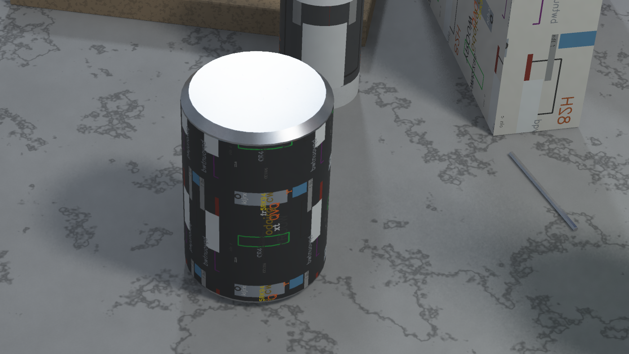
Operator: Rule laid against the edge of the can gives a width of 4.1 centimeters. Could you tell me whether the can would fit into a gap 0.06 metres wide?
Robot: Yes.
